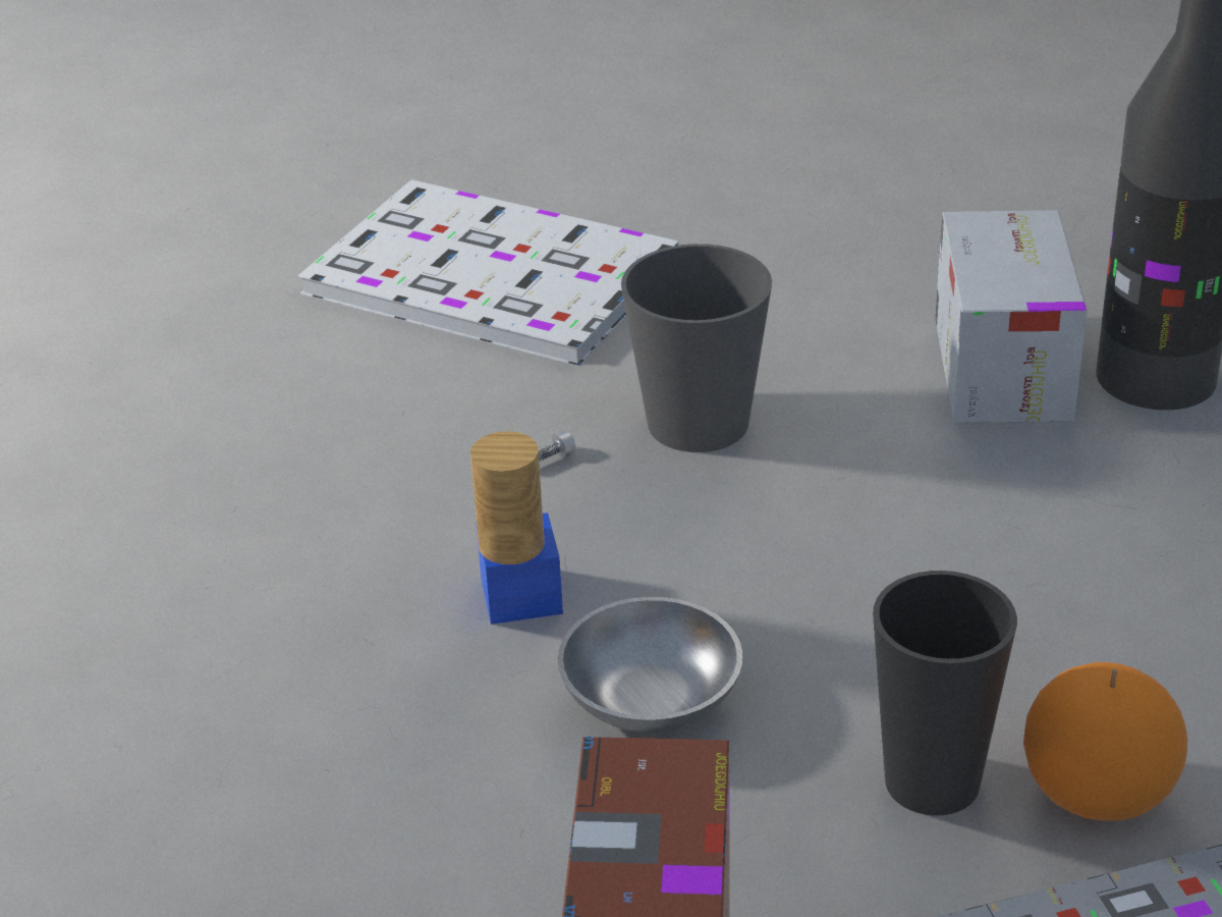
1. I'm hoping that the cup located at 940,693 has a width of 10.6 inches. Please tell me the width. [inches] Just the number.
2.3
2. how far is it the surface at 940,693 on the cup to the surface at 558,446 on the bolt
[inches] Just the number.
15
